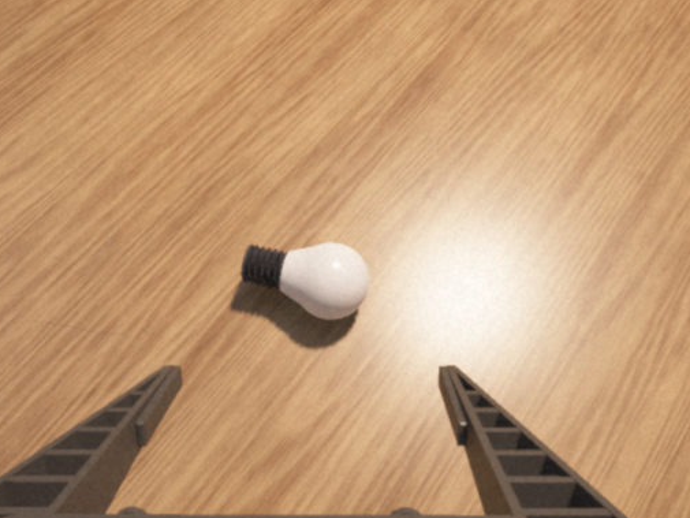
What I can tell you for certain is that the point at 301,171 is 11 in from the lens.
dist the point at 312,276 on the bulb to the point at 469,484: 3.7 in
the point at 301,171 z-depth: 11 in
